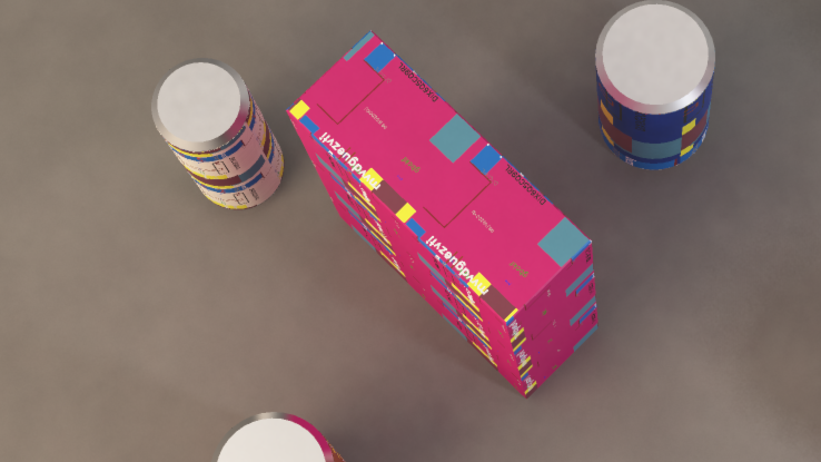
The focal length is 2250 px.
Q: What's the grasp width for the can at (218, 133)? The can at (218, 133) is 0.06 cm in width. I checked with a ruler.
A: About 5.1 cm, going by the photo. Is 0.06 cm a typo?
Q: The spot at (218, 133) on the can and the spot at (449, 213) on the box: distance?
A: 17 cm
